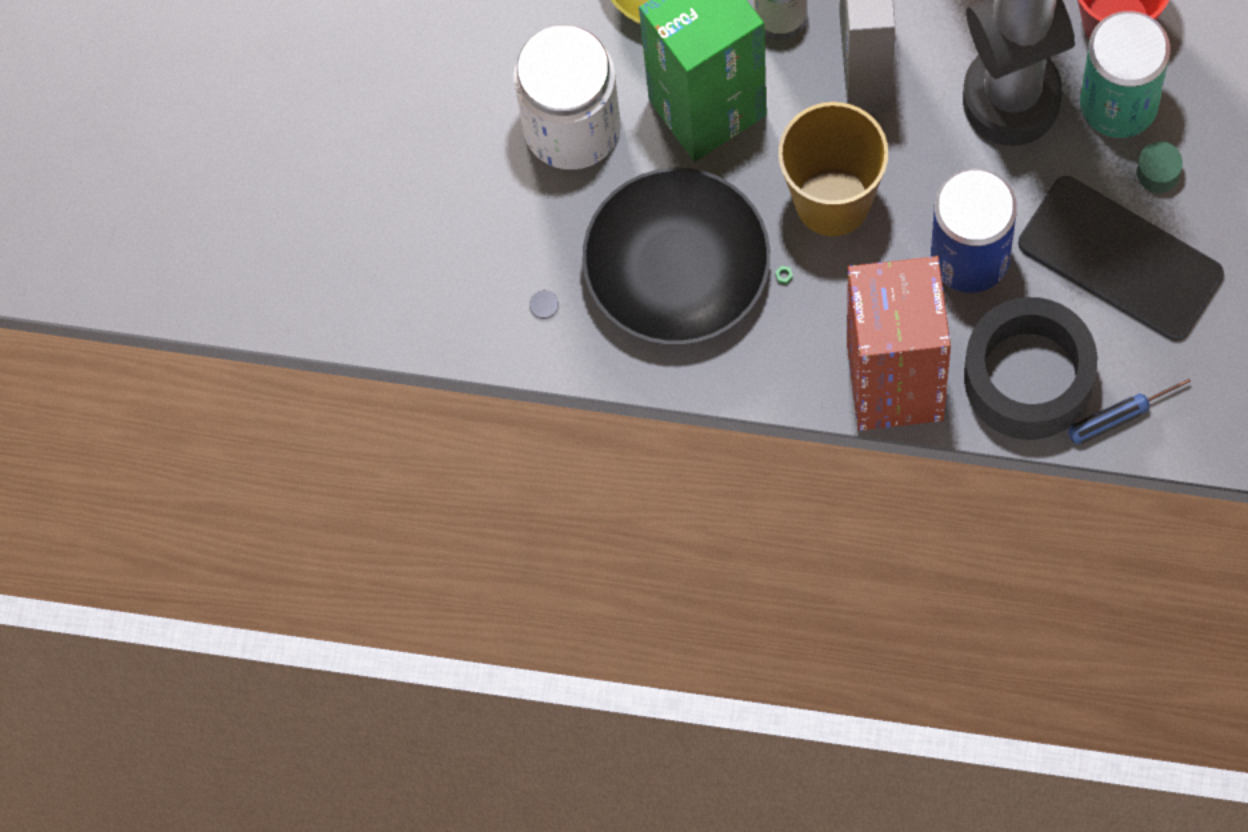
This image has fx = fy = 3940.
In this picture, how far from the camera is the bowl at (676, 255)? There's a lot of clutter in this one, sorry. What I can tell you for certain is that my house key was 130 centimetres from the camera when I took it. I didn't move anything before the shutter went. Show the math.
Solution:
Physical size ~ 15.3 cm
Endpoints: (583, 256), (770, 256)
Apparent size = 770 - 583 = 187 px
Depth = focal length * physical size / apparent size = 3940 * 15.3 / 187 = 322.4 cm
